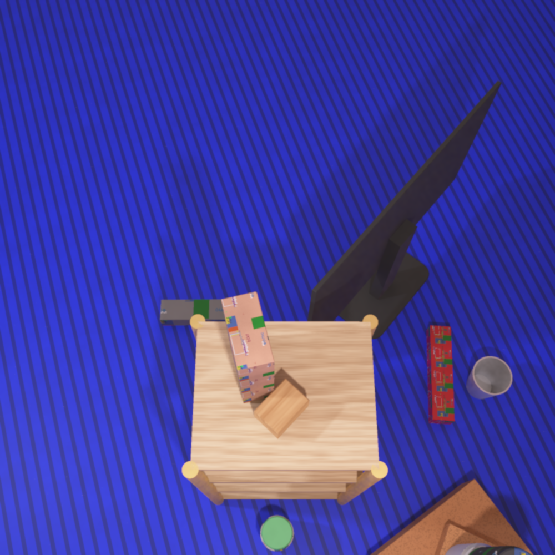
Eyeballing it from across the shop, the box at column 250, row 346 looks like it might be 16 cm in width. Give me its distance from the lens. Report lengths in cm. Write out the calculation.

Actual size ≈ 4.3 cm
Edges: (231, 351), (269, 342)
Size in pixels = √((269 - 231)² + (351 - 342)²) = 39 px
Focal length ≈ 650 px
Distance from the camera = focal length · actual size / size in pixels = 650 · 4.3 / 39 = 71.7 cm
